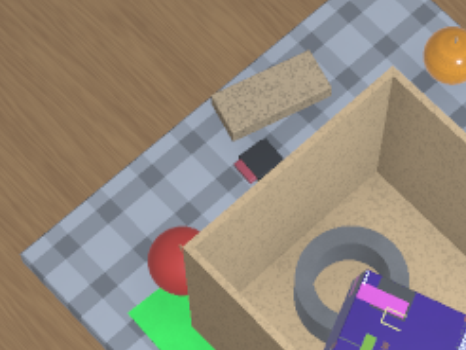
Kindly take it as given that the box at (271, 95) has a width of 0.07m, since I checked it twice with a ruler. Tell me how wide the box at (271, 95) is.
Based on your figure, 0.07m.
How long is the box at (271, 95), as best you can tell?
0.15m end to end.
